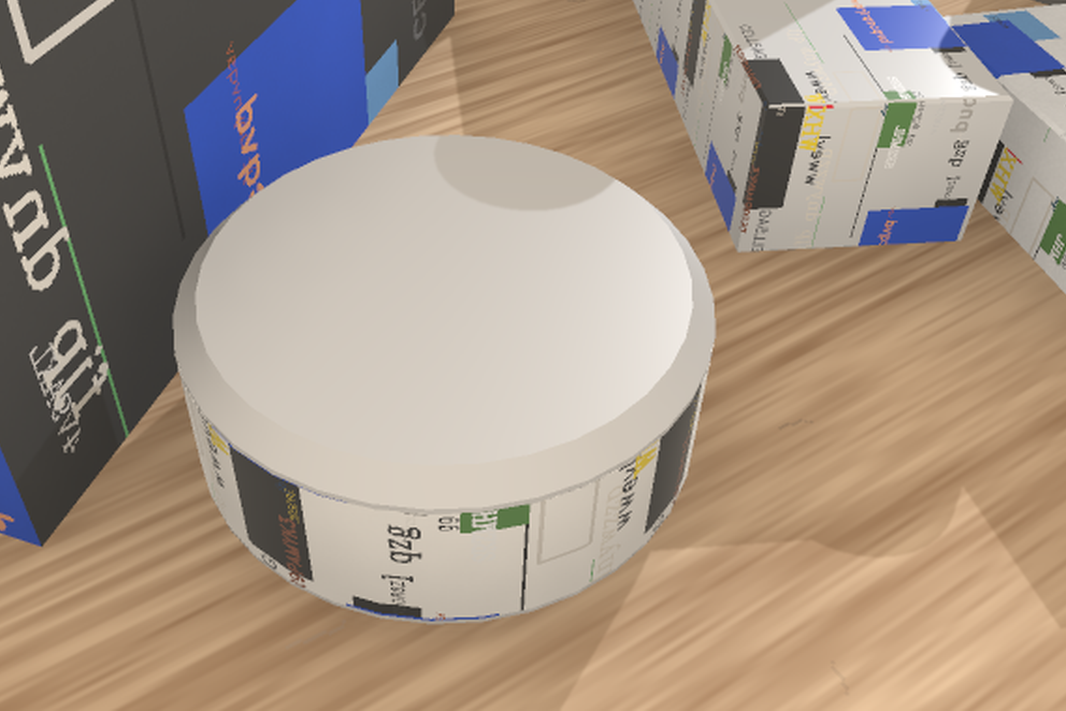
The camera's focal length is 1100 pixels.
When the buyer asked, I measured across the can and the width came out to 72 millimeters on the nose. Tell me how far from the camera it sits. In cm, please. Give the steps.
Actual size ≈ 7.2 cm (your figure)
Edge pixels: (182, 379), (705, 379)
Apparent size = 705 − 182 = 523 px
Depth = focal length × actual size / apparent size = 1100 × 7.2 / 523 = 15.1 cm
